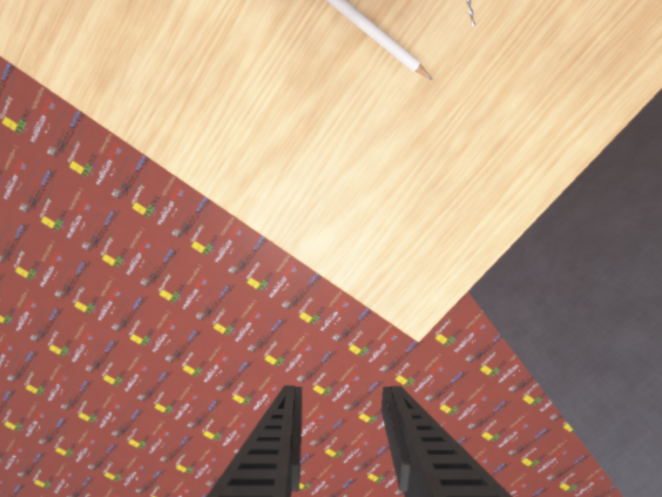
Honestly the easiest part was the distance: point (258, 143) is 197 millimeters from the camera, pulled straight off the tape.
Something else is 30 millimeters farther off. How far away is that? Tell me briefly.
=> It works out to 227 millimeters.
